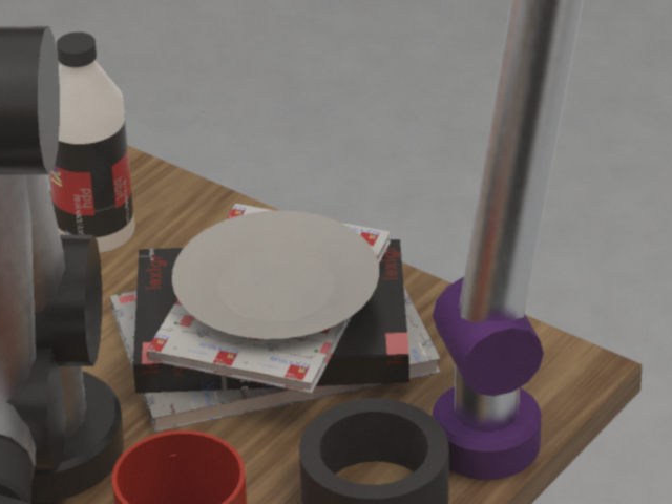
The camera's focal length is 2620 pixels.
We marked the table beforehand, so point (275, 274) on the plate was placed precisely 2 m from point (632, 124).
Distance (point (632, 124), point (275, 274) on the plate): 2 m
